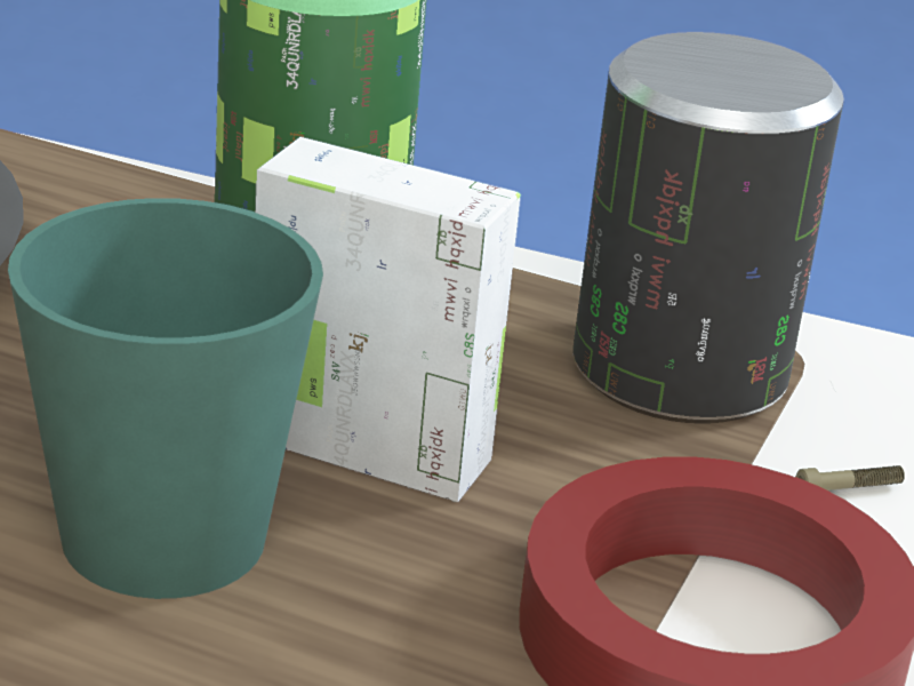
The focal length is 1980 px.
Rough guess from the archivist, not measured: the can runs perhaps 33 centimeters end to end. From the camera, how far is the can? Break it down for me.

Actual size ≈ 12.6 cm
Endpoints: (670, 419), (734, 36)
Size in pixels = √((734 - 670)² + (419 - 36)²) = 388 px
Distance = focal length · actual size / size in pixels = 1980 · 12.6 / 388 = 64.3 cm
